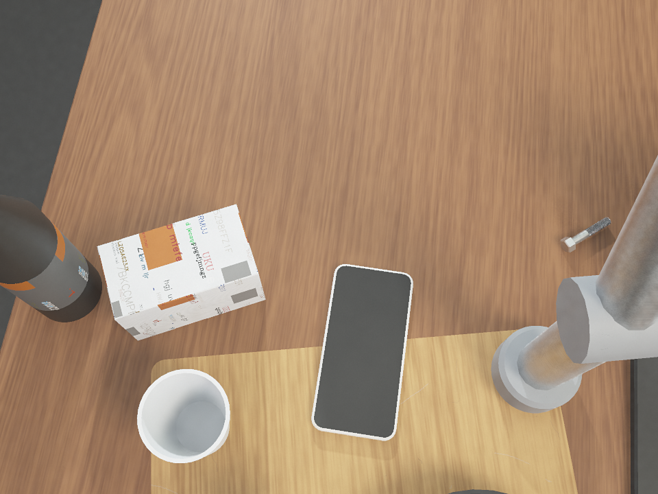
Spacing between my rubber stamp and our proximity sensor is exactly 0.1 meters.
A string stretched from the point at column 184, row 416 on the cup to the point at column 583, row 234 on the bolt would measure 0.39 meters.
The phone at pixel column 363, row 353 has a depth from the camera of 0.61 meters.
